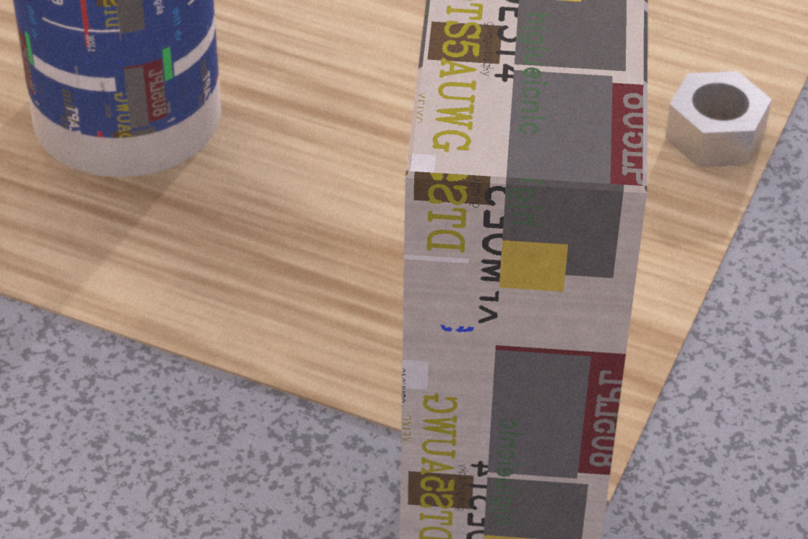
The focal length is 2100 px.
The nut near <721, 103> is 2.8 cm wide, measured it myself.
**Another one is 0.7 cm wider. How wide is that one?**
It works out to 3.5 cm.

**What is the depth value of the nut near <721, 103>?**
It's 60.9 cm away.

